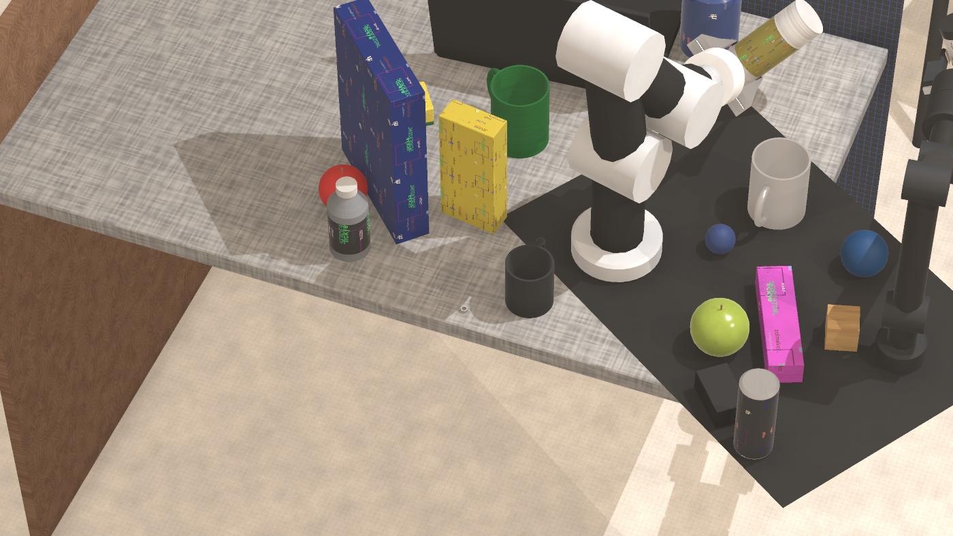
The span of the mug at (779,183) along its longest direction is 0.13 metres.
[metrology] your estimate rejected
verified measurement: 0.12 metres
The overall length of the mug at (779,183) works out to 0.12 metres.
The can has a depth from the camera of 3.52 metres.
